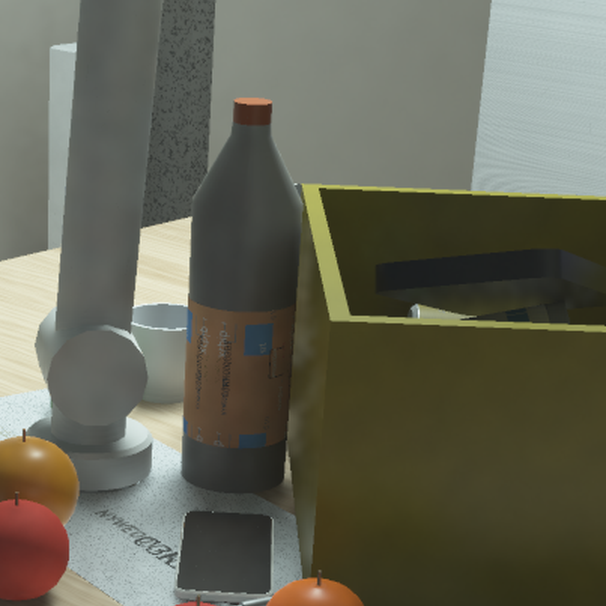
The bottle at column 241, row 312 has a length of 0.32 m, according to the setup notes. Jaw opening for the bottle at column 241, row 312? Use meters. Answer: 0.09 m
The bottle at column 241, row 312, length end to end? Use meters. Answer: 0.32 m
